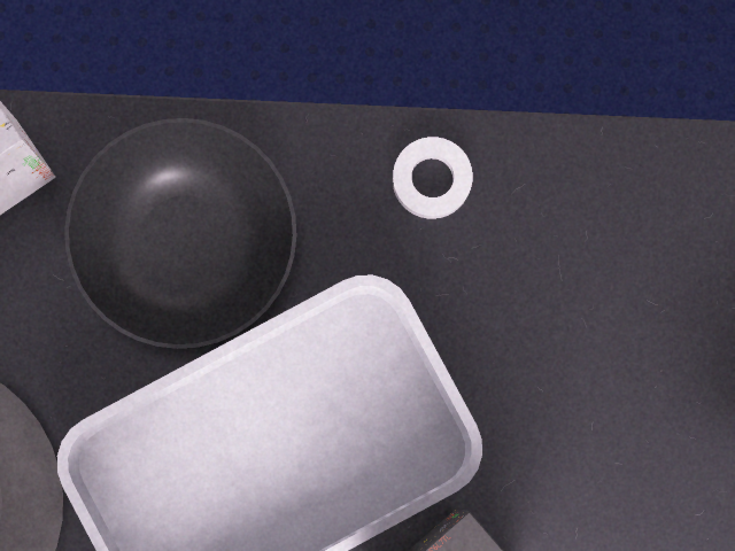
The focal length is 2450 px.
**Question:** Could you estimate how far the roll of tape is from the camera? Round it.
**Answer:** It's roughly 183 cm from the lens.

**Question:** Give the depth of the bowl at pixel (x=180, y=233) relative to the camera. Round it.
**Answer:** I'd say 184 cm.

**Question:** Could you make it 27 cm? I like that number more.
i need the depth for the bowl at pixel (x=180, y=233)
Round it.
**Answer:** Around 184 cm.

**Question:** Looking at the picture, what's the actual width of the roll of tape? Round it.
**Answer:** Close to 6 cm.

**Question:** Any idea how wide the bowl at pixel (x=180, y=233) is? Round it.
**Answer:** Approximately 17 cm.

